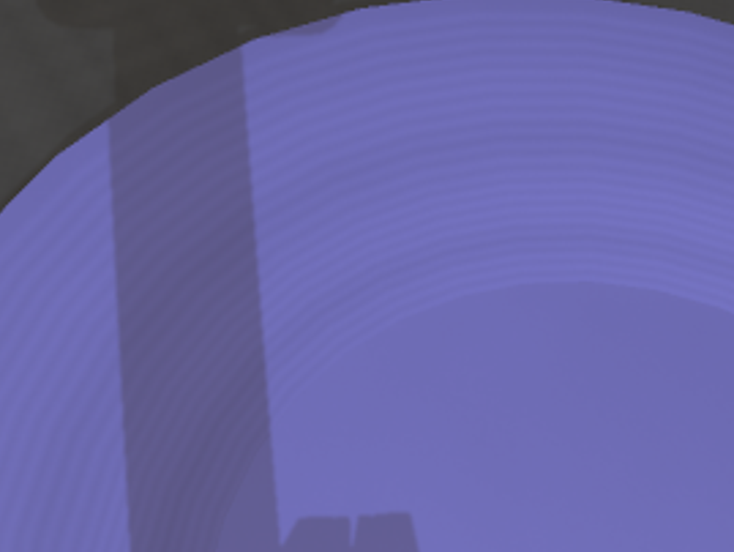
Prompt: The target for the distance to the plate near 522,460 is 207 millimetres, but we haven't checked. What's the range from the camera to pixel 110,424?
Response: 172 millimetres.

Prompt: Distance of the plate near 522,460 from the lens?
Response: 188 millimetres.

